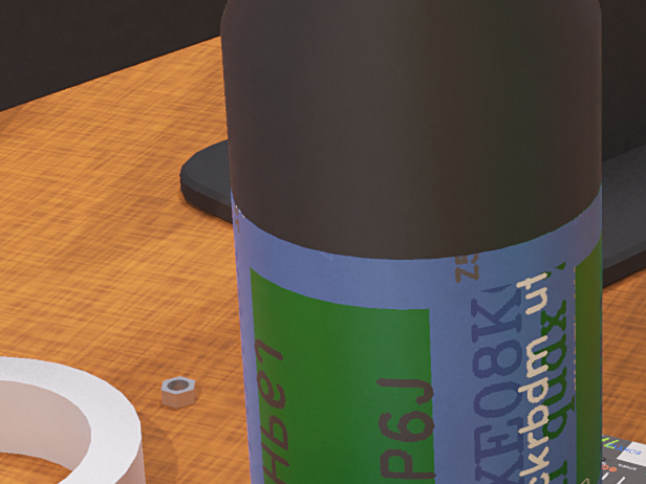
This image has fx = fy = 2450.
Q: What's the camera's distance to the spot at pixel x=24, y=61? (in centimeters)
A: Roughly 70.4 cm.
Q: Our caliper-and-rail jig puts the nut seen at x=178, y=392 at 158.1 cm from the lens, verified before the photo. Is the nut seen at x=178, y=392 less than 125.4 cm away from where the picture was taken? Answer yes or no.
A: No.
